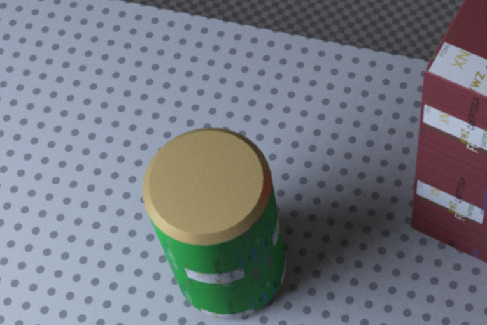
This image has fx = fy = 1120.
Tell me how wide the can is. Roughly 6.4 cm
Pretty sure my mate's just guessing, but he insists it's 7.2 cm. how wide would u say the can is Roughly 6.4 cm
